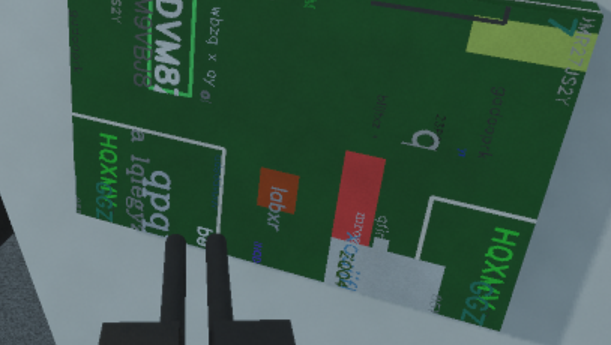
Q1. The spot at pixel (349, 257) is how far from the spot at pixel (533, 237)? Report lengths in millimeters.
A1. around 65 mm

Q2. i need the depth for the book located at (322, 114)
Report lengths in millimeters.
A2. around 234 mm

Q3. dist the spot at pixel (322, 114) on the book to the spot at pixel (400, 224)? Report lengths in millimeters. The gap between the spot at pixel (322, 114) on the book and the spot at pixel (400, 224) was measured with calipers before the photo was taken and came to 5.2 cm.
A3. 52 mm

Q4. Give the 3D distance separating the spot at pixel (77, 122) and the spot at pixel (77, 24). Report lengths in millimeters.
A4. around 45 mm

